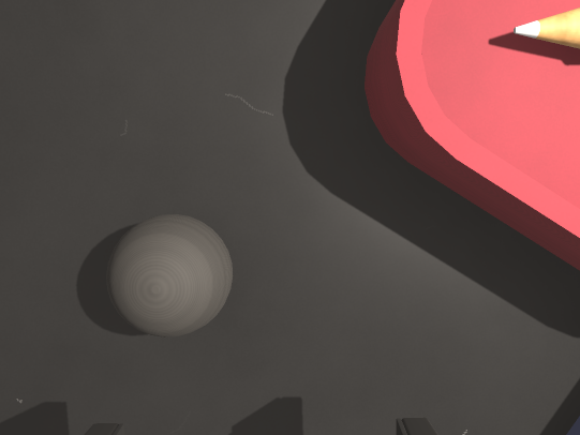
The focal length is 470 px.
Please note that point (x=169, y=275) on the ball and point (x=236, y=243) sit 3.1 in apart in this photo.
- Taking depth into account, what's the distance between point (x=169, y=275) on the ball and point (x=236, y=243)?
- 3.1 in.
